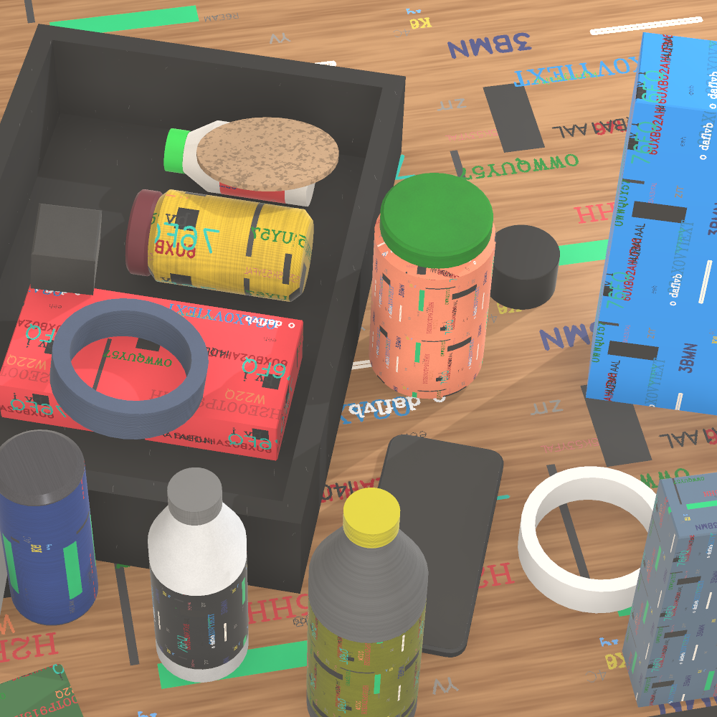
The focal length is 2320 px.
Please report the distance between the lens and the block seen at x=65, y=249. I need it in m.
1.48 m.
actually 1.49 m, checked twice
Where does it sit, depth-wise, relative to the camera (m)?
1.49 m.
